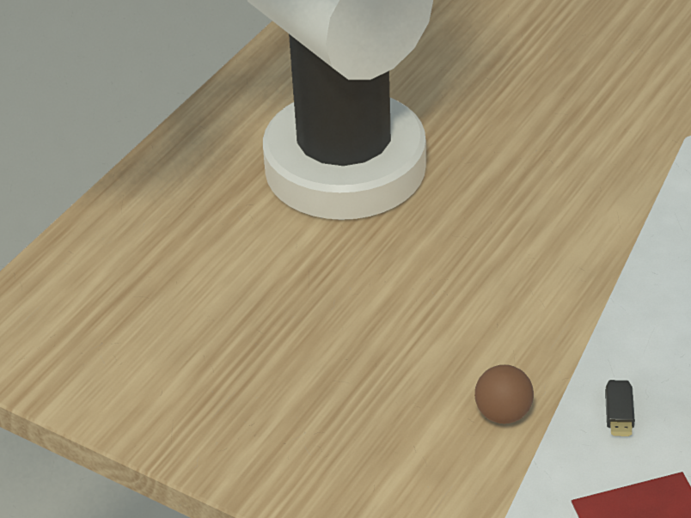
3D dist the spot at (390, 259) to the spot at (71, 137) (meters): 1.464
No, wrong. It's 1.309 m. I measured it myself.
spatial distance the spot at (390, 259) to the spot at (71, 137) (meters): 1.309
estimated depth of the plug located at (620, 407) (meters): 1.04
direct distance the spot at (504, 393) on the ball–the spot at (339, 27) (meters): 0.249
